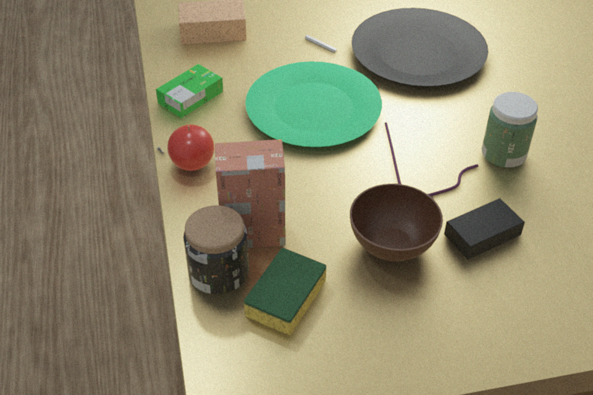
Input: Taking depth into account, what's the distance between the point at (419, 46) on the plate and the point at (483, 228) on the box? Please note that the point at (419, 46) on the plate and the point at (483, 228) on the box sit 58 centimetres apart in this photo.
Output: 58 centimetres
